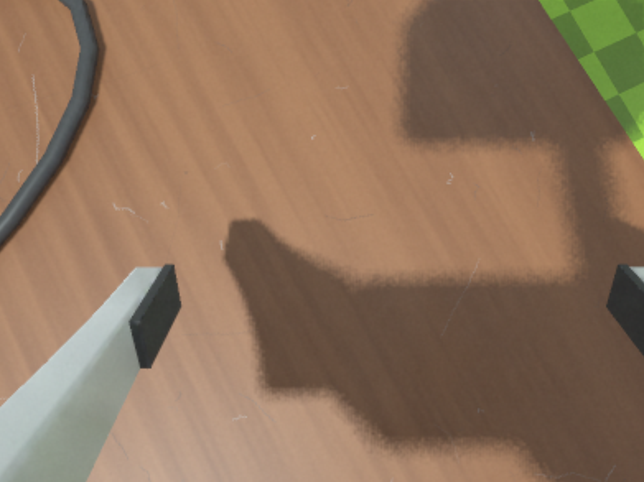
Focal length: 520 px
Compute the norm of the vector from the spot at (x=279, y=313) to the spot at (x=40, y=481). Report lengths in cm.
8.7 centimetres.

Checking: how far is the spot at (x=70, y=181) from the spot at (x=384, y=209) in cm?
9.5 centimetres.

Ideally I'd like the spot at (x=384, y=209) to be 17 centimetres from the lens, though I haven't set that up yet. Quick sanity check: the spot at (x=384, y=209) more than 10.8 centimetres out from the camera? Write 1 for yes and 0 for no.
1

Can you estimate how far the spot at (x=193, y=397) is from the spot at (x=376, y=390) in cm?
5.2 centimetres.

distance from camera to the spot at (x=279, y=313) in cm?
15.3 centimetres.

